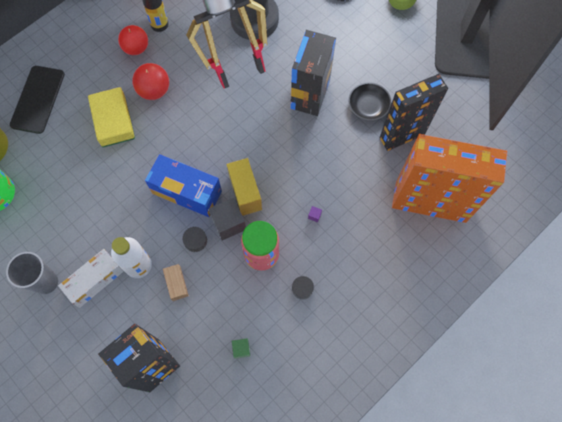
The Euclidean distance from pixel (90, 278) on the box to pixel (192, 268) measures 19 centimetres.
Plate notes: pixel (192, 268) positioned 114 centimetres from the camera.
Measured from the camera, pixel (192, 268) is 114 centimetres away.
